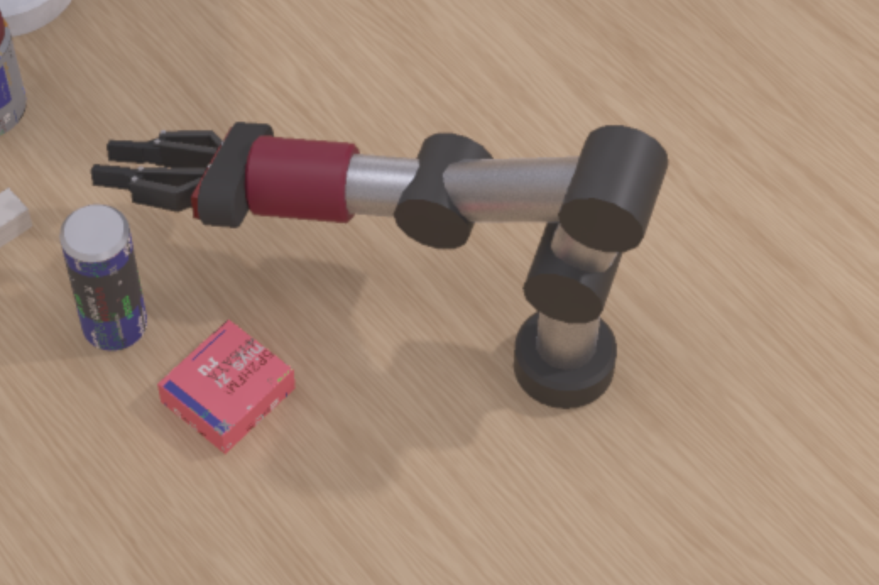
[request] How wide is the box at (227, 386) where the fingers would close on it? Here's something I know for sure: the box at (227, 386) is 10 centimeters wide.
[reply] You said it's 10 centimeters.
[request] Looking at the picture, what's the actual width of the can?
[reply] 6 centimeters
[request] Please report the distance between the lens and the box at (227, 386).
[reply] The depth is 192 centimeters.
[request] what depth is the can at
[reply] Depth: 188 centimeters.
